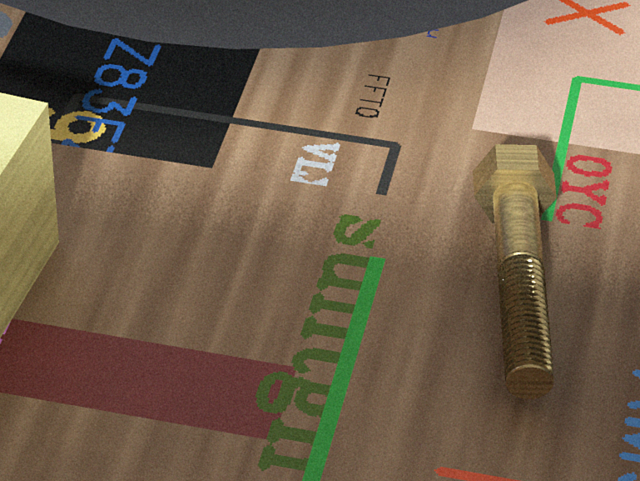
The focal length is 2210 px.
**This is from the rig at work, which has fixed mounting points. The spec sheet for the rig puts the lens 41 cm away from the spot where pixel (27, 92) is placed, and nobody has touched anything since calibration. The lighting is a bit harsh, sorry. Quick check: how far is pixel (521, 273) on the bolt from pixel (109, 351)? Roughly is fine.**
7 cm

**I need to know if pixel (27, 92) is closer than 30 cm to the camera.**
nope

